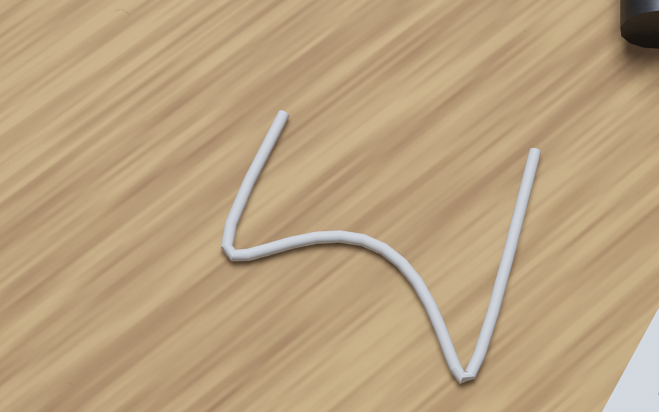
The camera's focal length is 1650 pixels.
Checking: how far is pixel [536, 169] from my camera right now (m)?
0.539 metres.
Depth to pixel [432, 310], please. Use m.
0.518 metres.
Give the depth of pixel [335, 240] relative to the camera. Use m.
0.527 metres.
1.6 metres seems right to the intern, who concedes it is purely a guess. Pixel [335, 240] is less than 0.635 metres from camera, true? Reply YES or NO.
YES.
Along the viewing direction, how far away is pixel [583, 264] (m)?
0.53 metres.
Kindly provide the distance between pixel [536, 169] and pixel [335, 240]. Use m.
0.071 metres.
